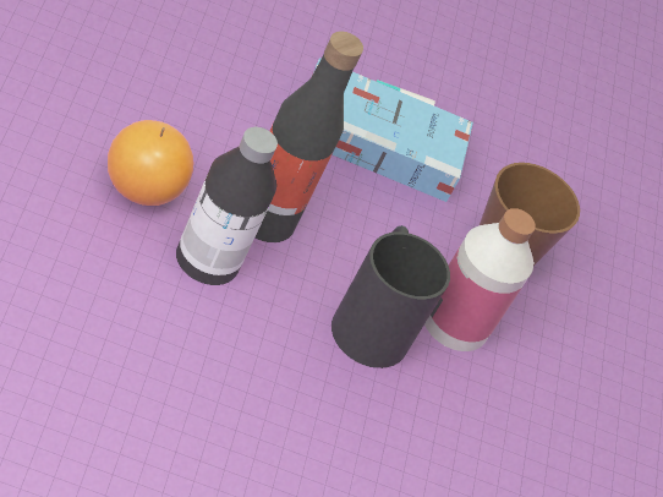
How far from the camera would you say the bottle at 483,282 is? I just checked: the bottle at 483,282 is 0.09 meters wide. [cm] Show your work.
True size ≈ 9.0 cm (as stated)
Opposite edges: (453, 257), (514, 298)
Size in pixels = √((514 − 453)² + (298 − 257)²) = 73 px
Focal length ≈ 1730 px
Distance from the camera = focal length × true size ÷ size in pixels = 1730 × 9.0 ÷ 73 = 213.3 cm
